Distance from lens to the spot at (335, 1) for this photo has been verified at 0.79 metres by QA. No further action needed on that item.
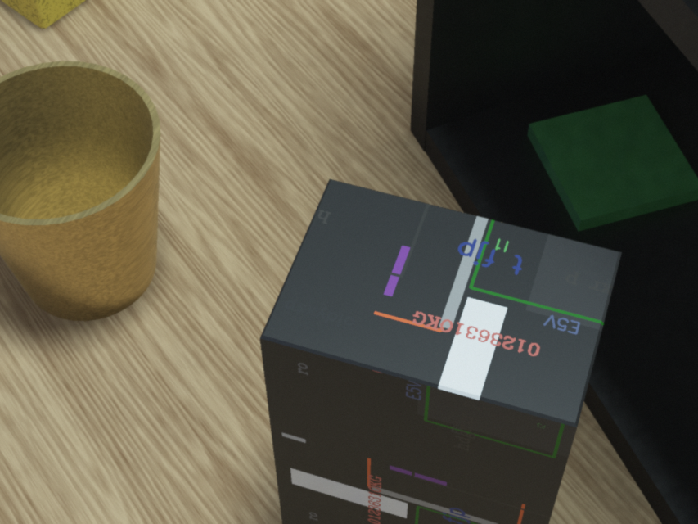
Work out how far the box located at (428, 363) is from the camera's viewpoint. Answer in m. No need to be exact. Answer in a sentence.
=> Relative to the camera, the box located at (428, 363) sits at a depth of 0.4 metres.
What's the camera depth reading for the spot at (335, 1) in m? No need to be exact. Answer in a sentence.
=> Along the camera's viewing axis, the spot at (335, 1) is 0.79 metres out.
